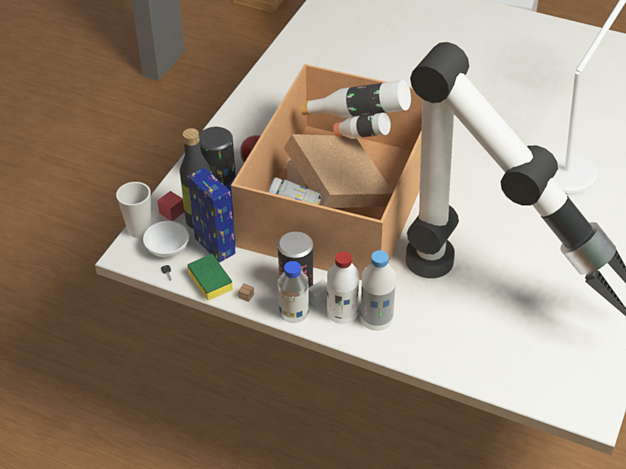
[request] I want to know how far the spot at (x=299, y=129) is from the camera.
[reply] 243 centimetres, roughly.
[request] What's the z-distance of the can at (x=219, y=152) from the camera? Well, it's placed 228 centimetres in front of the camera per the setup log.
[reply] 228 centimetres.
